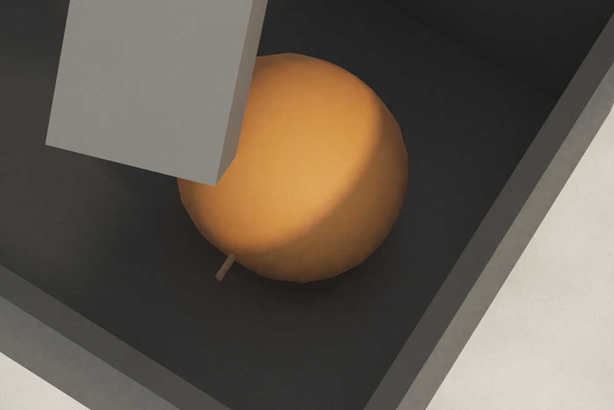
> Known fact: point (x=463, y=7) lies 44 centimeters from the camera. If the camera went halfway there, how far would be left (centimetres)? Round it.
22
